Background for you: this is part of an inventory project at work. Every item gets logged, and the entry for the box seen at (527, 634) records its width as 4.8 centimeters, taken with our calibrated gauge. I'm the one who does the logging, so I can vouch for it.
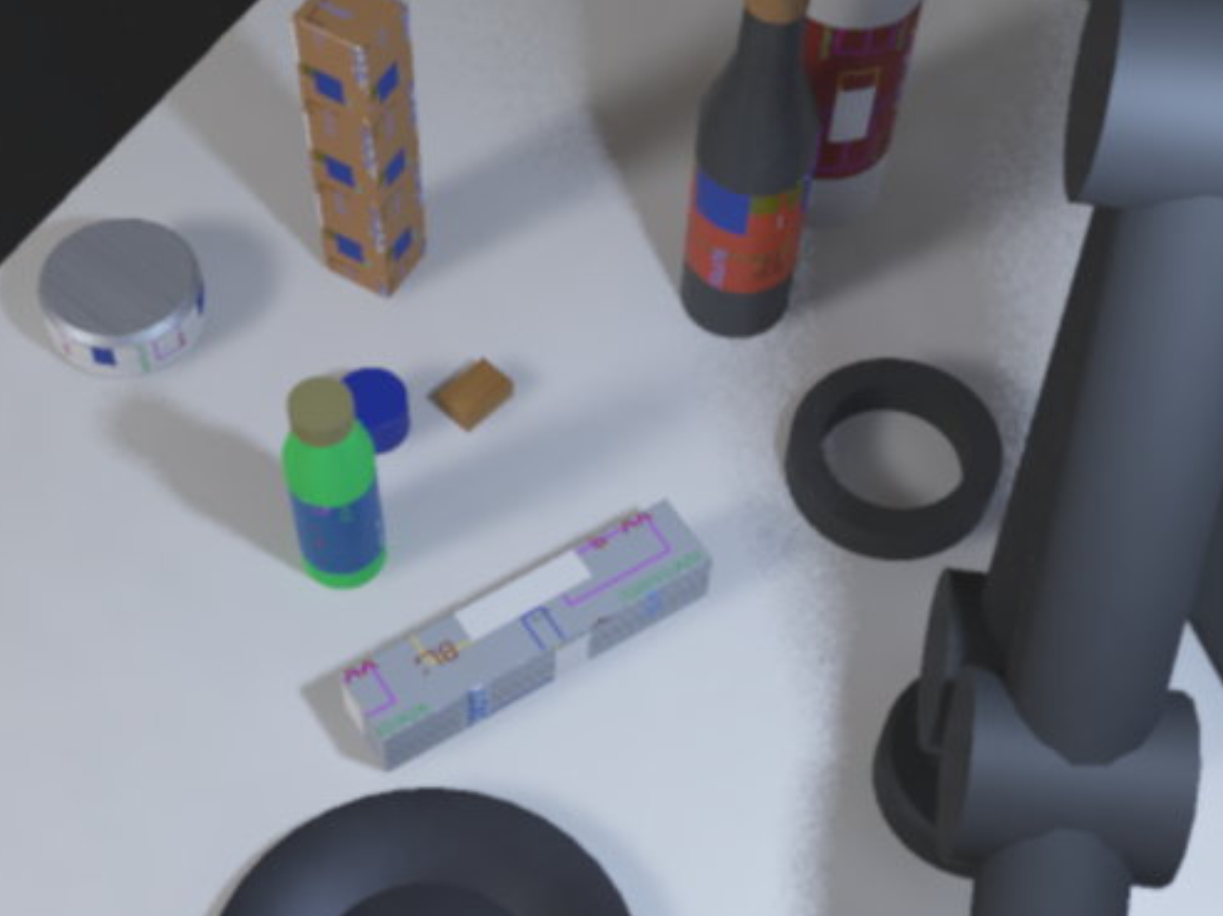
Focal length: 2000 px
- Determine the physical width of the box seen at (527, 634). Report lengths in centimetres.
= 4.8
